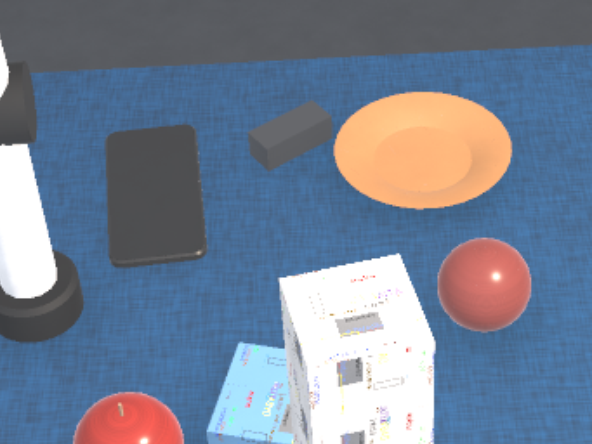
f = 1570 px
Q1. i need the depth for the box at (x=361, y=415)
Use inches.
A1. 34.3

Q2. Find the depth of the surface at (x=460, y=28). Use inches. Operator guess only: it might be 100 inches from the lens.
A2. 99.5

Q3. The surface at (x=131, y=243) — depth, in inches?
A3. 47.1

